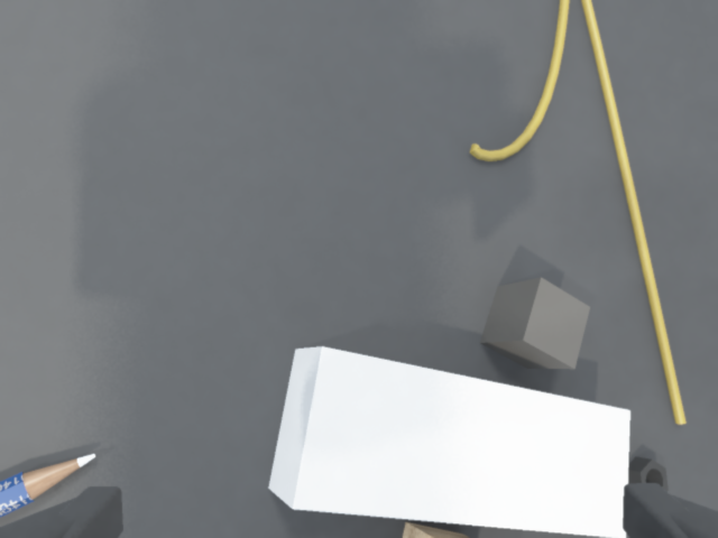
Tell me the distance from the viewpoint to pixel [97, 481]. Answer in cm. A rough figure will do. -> 19 cm
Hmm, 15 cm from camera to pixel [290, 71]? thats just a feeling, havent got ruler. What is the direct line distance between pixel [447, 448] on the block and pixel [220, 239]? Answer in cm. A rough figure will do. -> 12 cm
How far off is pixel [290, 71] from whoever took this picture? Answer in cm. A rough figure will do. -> 24 cm
